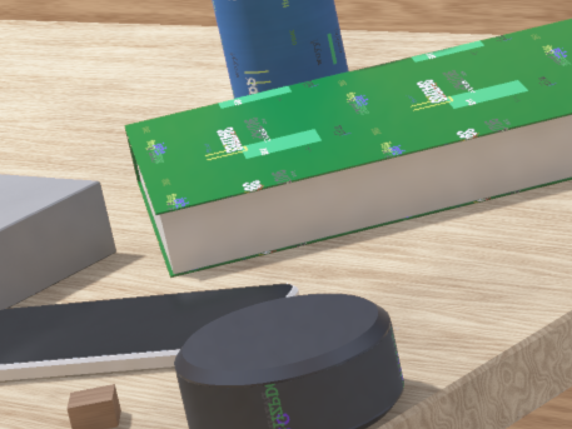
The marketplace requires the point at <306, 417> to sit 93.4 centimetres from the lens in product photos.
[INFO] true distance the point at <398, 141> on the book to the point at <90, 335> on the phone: 18.8 centimetres
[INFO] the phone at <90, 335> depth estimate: 123 centimetres
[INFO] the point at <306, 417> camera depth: 106.9 centimetres
